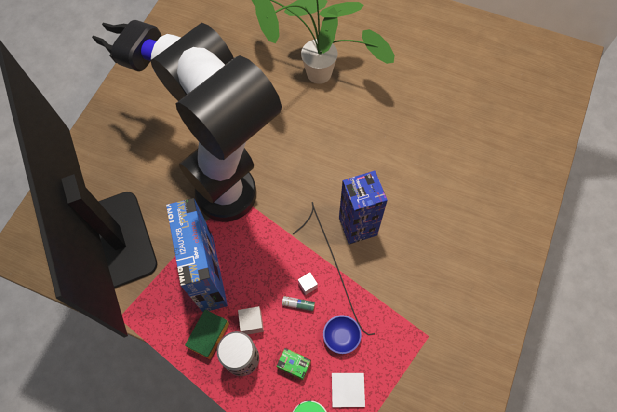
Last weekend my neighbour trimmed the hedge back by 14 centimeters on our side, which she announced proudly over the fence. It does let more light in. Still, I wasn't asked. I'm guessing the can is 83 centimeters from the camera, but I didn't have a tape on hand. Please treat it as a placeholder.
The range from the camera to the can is 109 centimeters.
